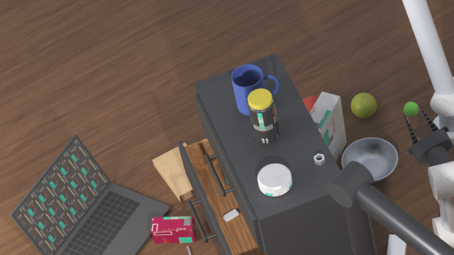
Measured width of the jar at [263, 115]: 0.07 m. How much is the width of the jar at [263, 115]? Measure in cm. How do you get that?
Physical span = 7.0 cm, as given
Answer: 7.0 cm
